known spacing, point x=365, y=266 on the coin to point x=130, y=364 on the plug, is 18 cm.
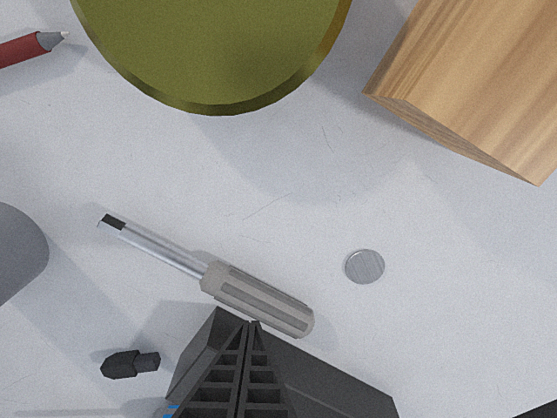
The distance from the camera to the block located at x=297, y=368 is 22 cm.
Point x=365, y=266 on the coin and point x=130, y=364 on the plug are 18 cm apart.
